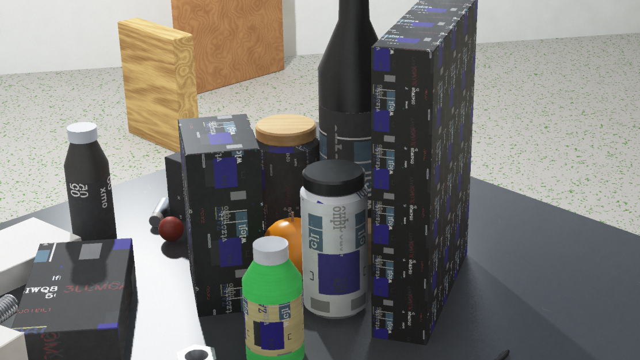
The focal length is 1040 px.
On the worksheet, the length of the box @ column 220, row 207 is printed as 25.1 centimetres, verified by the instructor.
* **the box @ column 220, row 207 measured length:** 25.1 centimetres
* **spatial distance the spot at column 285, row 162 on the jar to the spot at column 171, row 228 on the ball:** 19.2 centimetres
